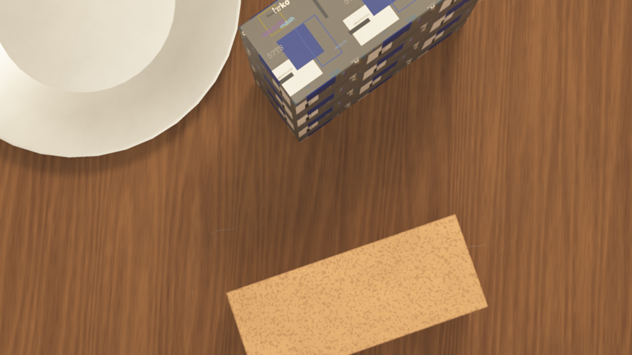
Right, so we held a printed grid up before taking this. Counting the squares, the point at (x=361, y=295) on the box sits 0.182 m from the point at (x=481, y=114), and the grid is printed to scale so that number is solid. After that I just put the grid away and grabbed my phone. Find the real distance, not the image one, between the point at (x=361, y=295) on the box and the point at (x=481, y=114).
0.182 m

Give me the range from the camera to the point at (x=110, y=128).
~0.785 m

